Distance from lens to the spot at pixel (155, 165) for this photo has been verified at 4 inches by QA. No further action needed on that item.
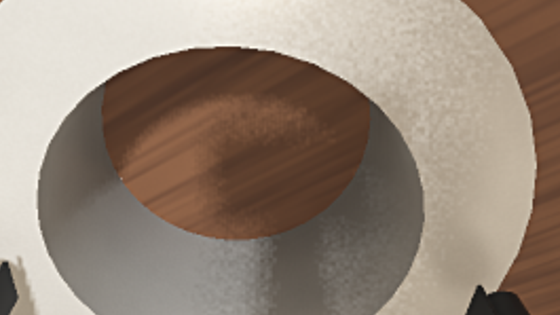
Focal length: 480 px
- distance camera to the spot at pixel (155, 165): 4 inches.
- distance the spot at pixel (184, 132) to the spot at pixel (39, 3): 2 inches.
